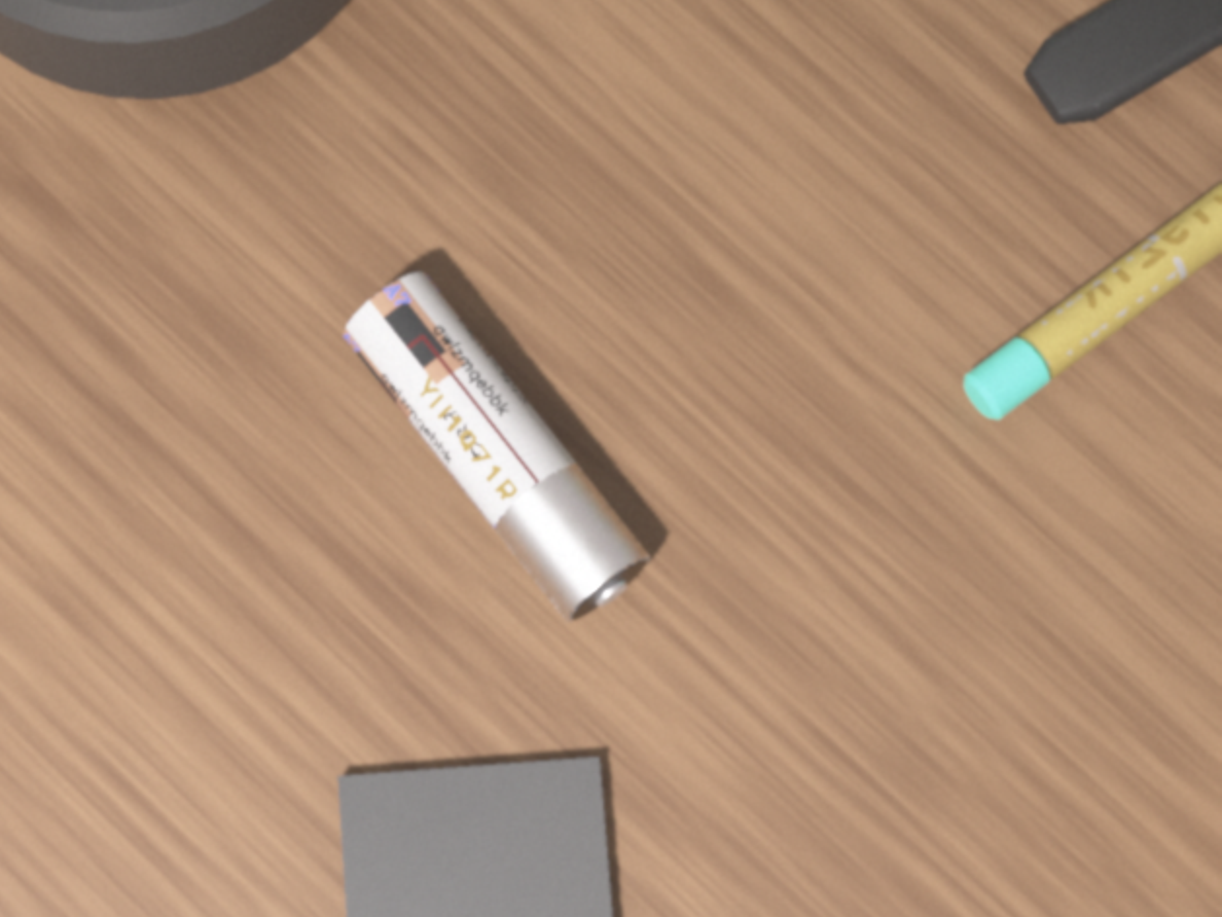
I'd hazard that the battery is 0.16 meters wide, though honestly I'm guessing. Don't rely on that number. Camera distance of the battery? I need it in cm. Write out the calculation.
True size ≈ 1.8 cm
Edge pixels: (455, 478), (536, 414)
Apparent size = √((536 − 455)² + (478 − 414)²) = 103 px
Focal length ≈ 2960 px
Depth = focal length × true size / apparent size = 2960 × 1.8 / 103 = 51.7 cm
